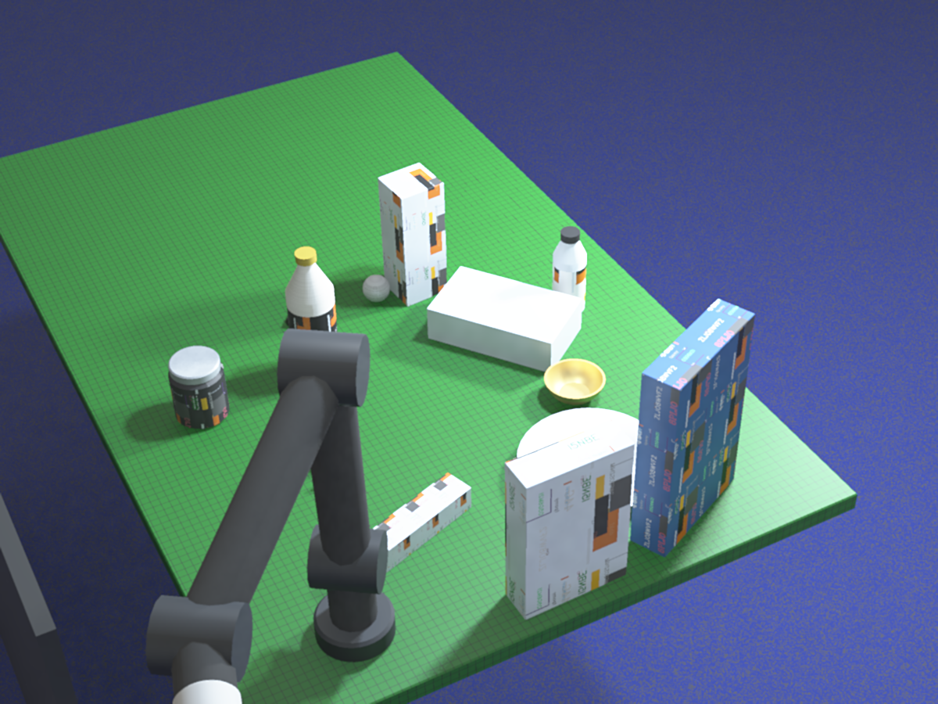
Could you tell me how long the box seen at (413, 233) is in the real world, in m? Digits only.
0.22

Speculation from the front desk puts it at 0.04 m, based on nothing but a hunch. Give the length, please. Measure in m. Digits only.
0.22

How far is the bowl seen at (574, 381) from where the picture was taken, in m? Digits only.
2.24

